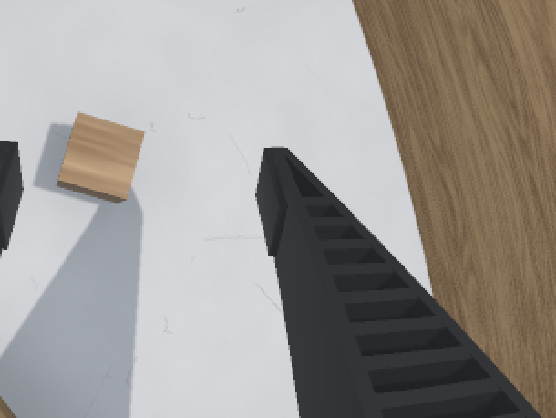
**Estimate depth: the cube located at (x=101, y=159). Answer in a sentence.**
That's 20.1 cm.

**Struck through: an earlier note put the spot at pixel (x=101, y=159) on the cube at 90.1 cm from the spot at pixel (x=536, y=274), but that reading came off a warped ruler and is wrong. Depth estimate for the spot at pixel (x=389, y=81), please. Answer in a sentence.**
It's about 63.8 cm away.

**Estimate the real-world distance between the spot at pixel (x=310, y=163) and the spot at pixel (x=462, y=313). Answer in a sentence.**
I'd say 43.2 cm.

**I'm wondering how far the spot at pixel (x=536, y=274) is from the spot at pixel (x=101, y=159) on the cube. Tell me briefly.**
Somewhere around 44.4 cm.

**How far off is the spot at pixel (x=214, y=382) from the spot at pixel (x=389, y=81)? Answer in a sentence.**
I get 47.5 cm.

